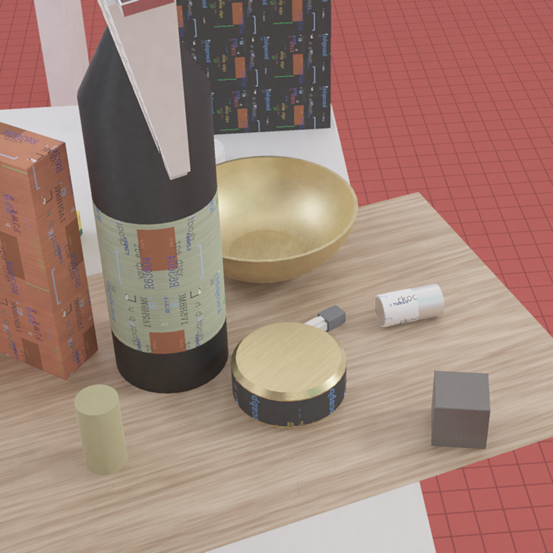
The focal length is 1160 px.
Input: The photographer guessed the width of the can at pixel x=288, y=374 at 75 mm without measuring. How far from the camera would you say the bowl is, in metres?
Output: 1.035 meters
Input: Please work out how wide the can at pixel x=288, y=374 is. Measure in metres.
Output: 0.082 meters
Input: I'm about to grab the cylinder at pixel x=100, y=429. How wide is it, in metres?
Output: 0.029 meters
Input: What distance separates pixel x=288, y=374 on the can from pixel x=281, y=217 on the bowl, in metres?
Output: 0.239 meters
